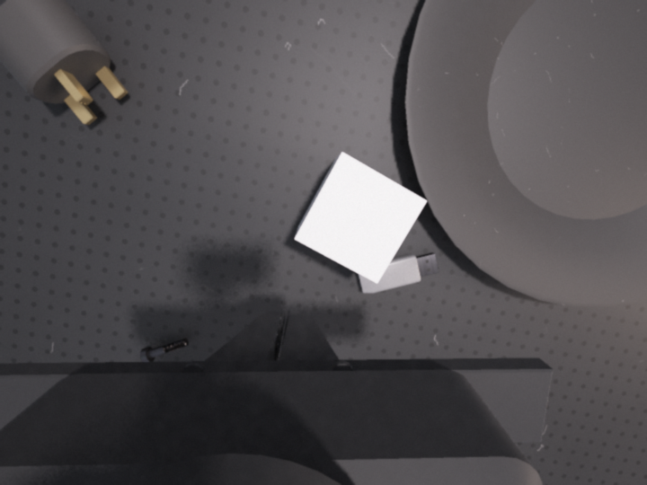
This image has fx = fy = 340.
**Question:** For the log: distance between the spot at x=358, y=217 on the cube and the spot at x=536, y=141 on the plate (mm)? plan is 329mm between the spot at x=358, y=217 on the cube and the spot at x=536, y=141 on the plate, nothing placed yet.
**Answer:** around 121mm

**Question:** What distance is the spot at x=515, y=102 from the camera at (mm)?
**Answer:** around 191mm

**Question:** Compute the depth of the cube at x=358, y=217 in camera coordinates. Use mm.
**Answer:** around 158mm

